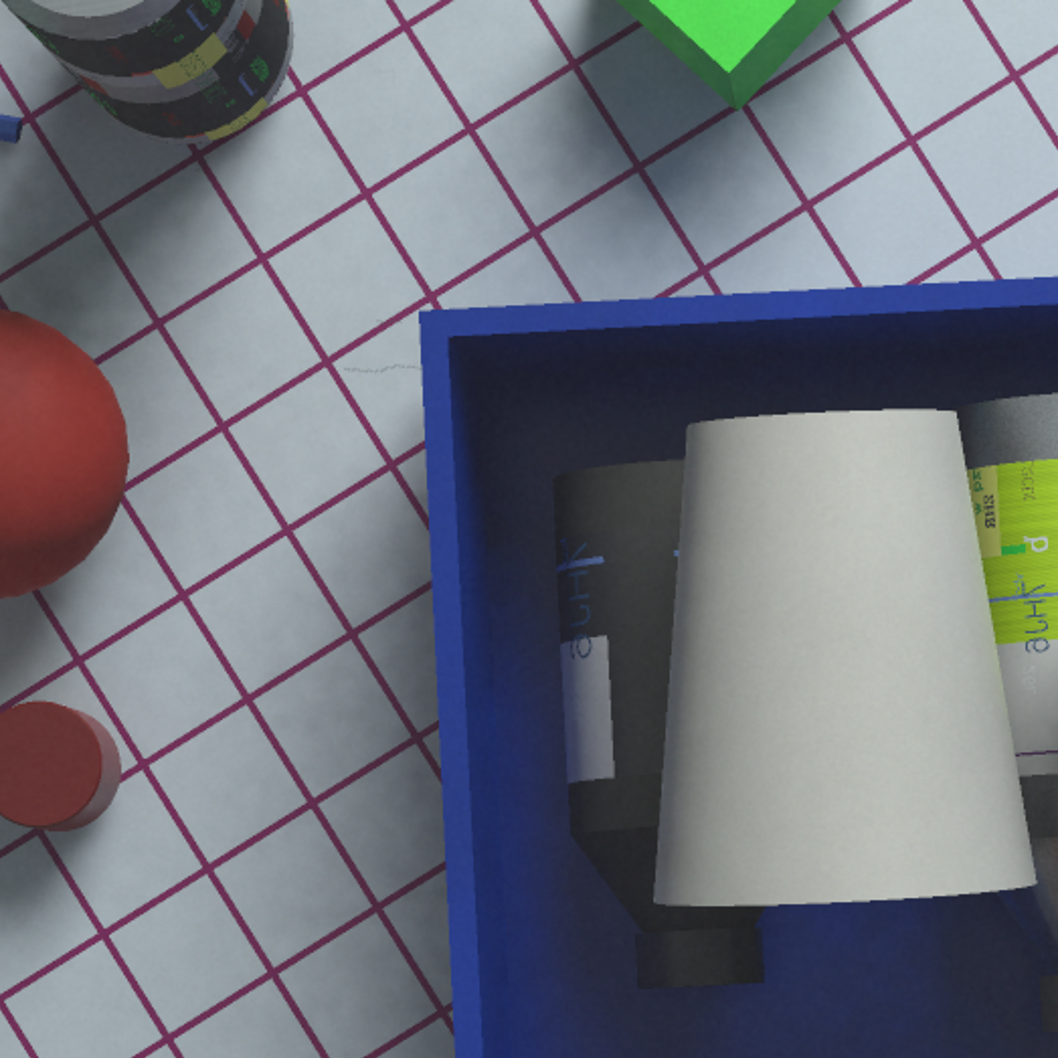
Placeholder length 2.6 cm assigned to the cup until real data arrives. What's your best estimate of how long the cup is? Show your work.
Distance ≈ 100.3 cm
Edges: (821, 414), (846, 901)
Apparent span = √((846 - 821)² + (901 - 414)²) = 488 px
Focal length ≈ 4670 px
Physical span = distance · apparent span / focal length = 100.3 · 488 / 4670 = 10.5 cm
